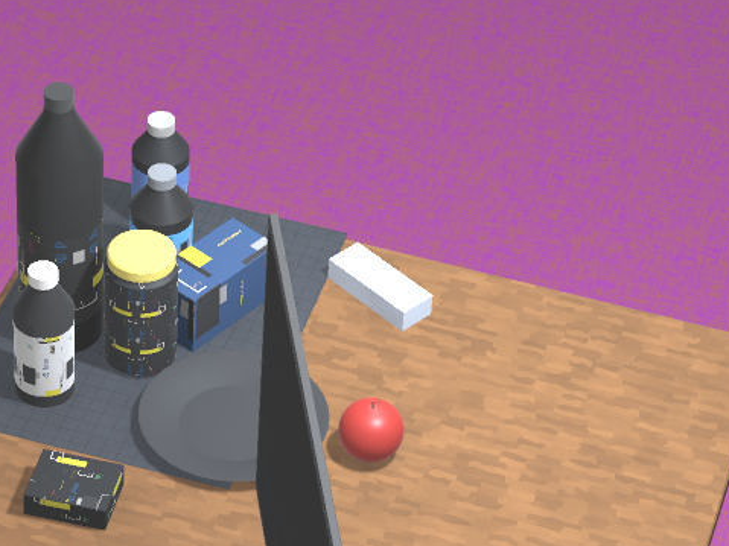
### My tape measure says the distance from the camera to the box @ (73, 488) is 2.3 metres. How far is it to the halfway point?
That would be 1.15 metres.

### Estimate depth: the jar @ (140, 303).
That's 2.37 metres.

